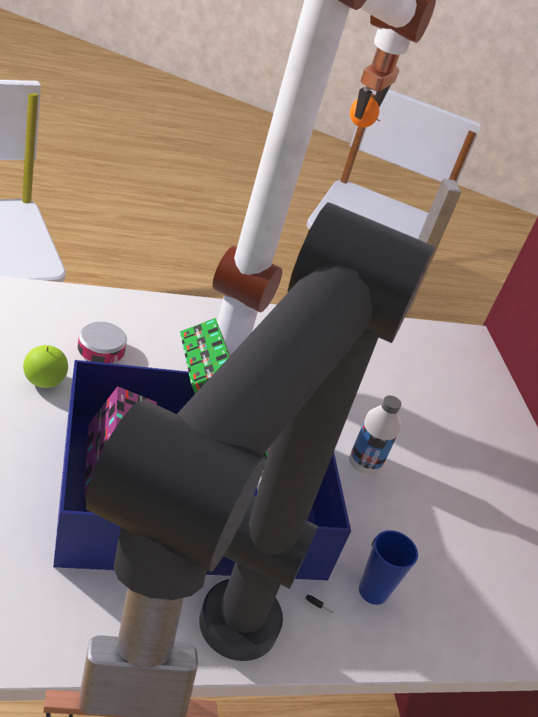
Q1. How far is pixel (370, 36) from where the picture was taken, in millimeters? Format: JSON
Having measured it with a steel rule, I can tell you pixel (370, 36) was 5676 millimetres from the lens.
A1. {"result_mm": 5676}

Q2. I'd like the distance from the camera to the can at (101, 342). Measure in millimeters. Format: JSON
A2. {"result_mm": 1980}

